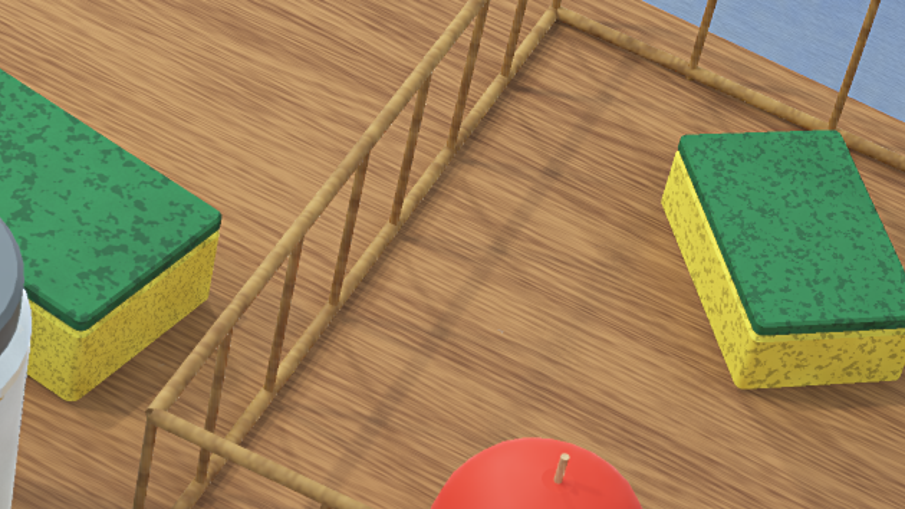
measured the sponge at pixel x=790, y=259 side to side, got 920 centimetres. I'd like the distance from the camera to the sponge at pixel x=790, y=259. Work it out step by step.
920 centimetres can't be right, so I'll go by the picture.
Physical size ≈ 6.6 cm
Endpoints: (698, 294), (880, 220)
Size in the image = √((880 − 698)² + (294 − 220)²) = 196 px
Focal length ≈ 3200 px
Depth = focal length × physical size / size in the image = 3200 × 6.6 / 196 = 107.8 cm
